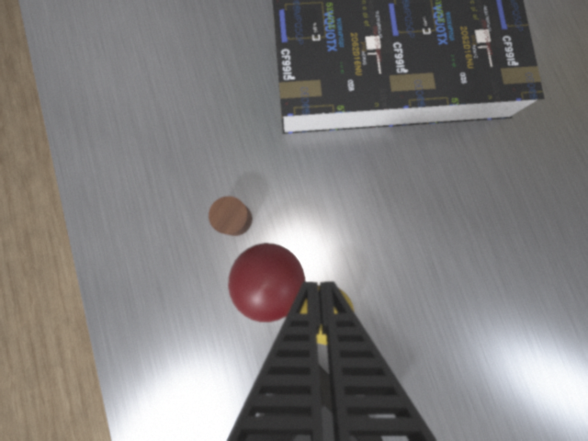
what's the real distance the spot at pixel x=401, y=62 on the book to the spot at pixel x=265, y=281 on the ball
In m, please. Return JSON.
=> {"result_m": 0.205}
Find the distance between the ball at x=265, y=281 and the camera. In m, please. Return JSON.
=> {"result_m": 0.151}
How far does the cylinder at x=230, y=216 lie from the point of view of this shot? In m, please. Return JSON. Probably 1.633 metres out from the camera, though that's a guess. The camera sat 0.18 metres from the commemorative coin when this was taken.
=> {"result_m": 0.186}
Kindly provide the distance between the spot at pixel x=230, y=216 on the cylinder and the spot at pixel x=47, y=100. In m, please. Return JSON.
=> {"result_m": 0.211}
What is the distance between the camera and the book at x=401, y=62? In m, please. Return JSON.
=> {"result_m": 0.199}
